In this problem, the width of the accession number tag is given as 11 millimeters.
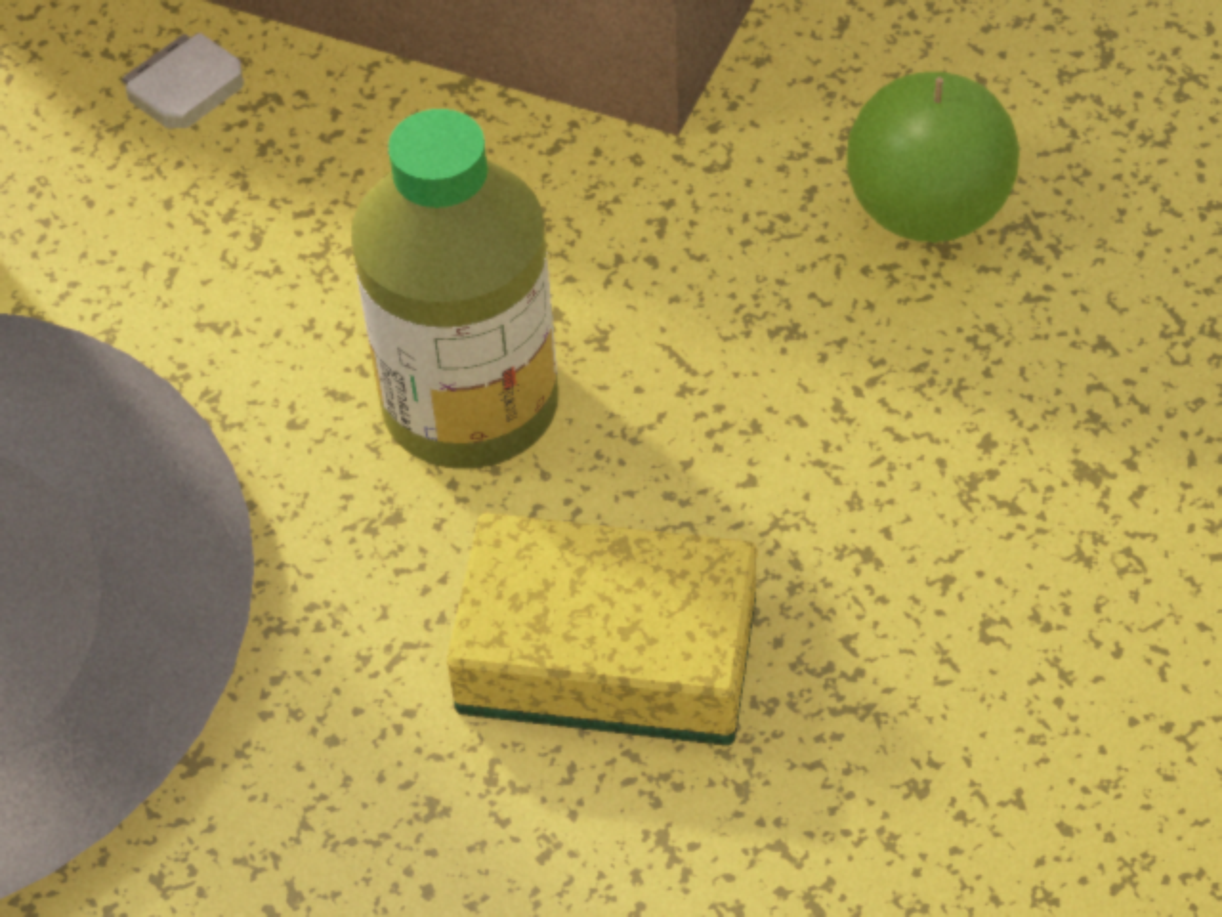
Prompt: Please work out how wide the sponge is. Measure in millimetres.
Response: 64

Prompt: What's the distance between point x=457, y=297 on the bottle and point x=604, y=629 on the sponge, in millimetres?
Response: 114

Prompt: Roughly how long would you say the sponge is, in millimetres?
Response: 92

